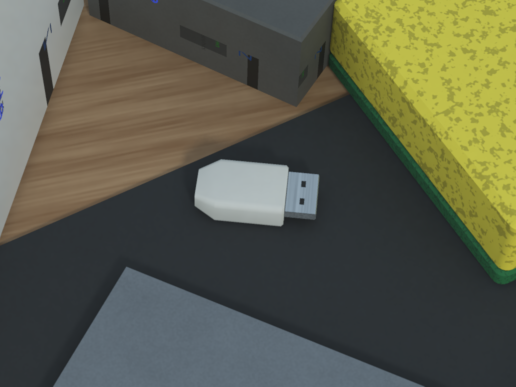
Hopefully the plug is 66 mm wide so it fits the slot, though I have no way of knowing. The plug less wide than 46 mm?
yes
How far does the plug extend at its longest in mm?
34
